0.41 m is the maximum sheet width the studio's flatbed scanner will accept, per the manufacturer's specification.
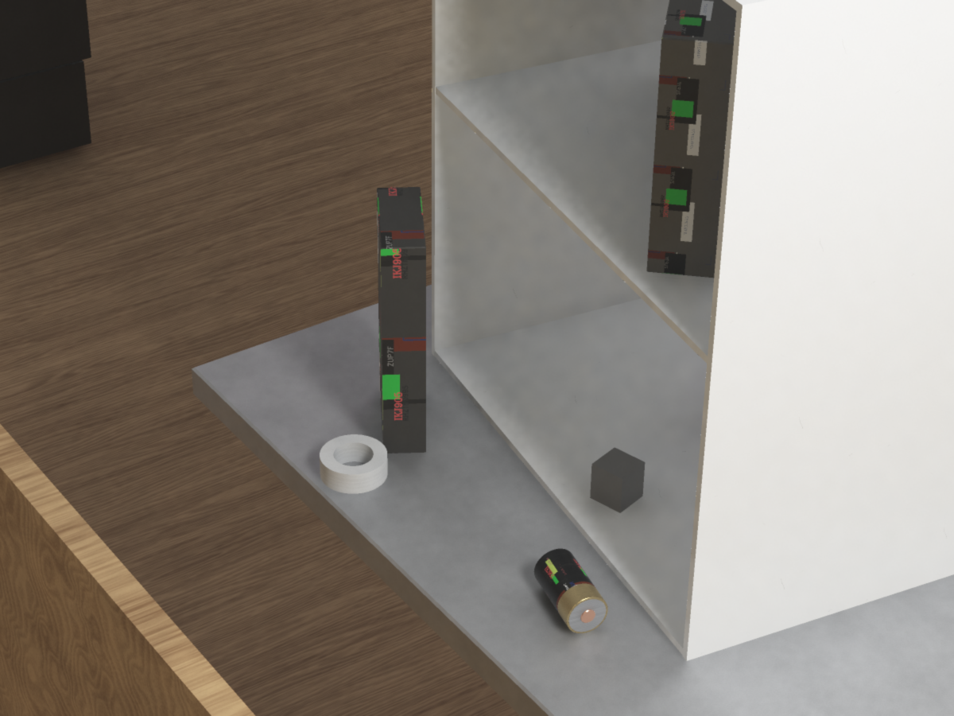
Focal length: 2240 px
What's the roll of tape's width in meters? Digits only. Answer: 0.05
